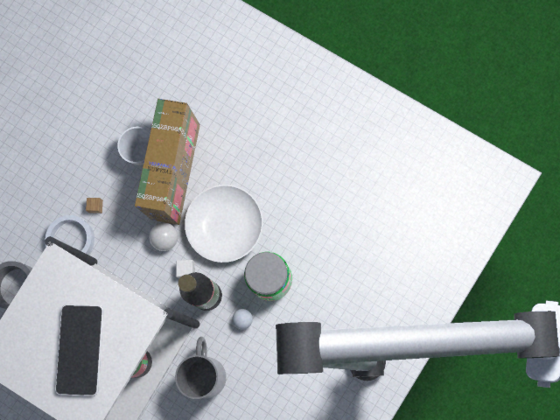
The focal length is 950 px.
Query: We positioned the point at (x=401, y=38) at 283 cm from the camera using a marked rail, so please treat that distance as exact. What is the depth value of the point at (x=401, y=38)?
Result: The stated value is 283 cm.
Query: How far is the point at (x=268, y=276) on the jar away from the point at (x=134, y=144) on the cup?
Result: I get 41 cm.
